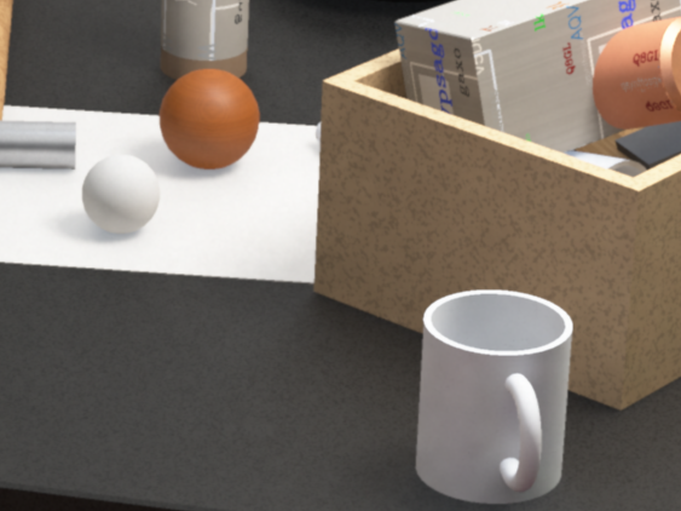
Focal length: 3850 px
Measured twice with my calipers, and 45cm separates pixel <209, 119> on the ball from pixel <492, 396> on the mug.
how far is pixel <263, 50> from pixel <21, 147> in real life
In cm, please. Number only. 28
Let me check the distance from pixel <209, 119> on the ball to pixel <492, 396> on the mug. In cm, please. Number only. 45
